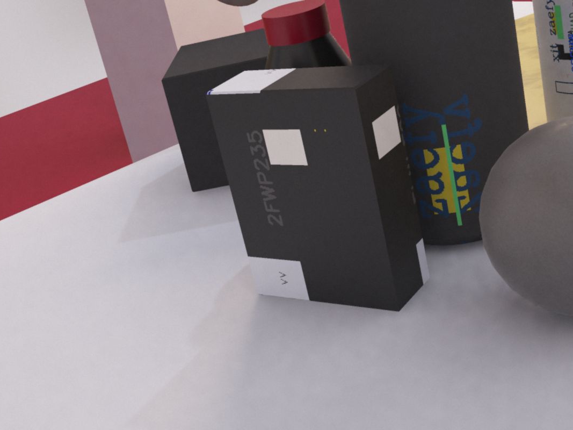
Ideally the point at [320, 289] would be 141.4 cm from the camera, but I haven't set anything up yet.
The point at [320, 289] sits 40.4 cm from the camera.
